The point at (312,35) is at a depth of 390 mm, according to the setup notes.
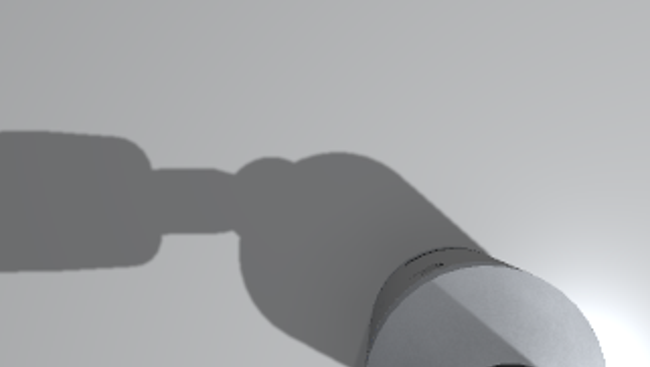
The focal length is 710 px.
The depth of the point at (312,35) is 390 mm.
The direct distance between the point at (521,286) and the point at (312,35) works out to 206 mm.
